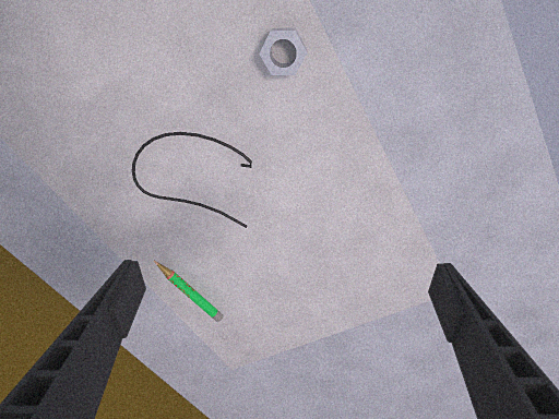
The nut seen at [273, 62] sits 35.8 cm from the camera.
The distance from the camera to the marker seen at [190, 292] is 52.7 cm.
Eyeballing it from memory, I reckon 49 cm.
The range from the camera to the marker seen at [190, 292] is 52.7 cm.
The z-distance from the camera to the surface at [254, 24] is 35.8 cm.
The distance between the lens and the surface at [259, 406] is 67.9 cm.
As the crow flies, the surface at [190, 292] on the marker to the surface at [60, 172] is 22.2 cm.
